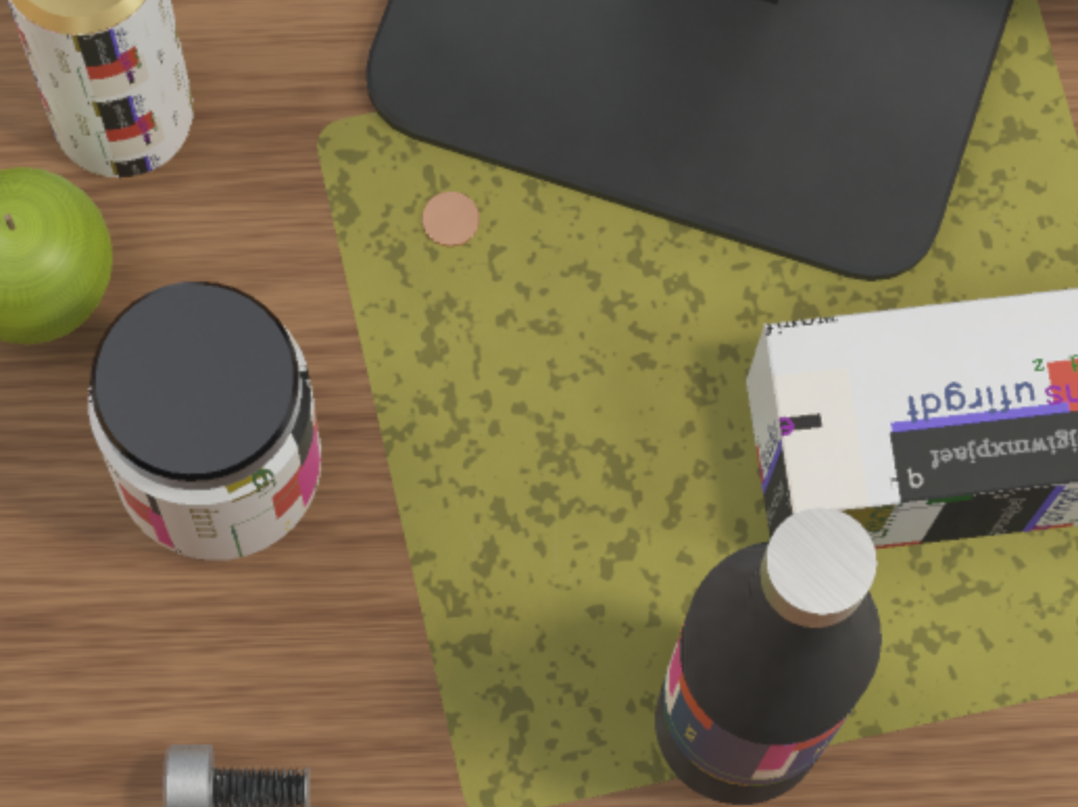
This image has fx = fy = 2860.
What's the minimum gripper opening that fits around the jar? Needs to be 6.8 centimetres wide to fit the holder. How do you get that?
Depth ≈ 93.5 cm
Edge pixels: (101, 447), (311, 394)
Span in pixels = √((311 − 101)² + (447 − 394)²) = 217 px
True span = depth × span in pixels / focal length = 93.5 × 217 / 2860 = 7.1 cm
